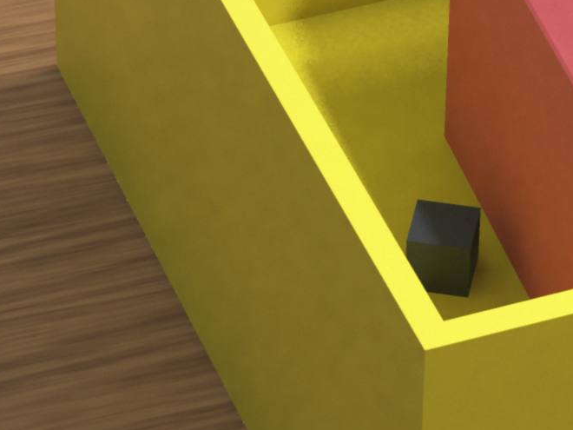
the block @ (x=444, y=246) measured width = 0.7 inches
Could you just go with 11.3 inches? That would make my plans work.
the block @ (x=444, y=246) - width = 0.7 inches
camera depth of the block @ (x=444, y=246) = 40.8 inches
